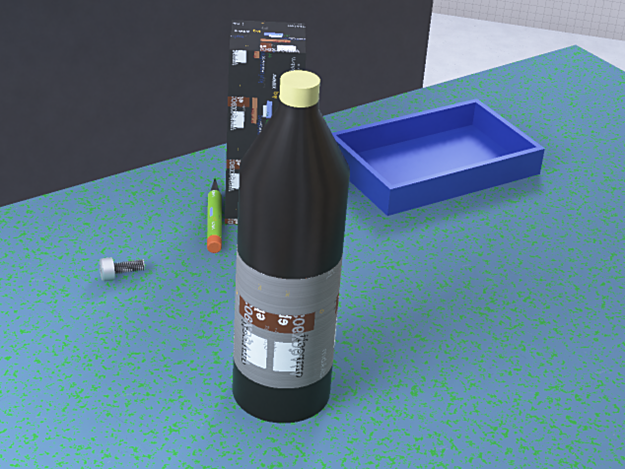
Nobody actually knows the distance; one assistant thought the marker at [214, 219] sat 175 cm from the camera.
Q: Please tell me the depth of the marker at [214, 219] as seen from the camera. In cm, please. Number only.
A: 130.9
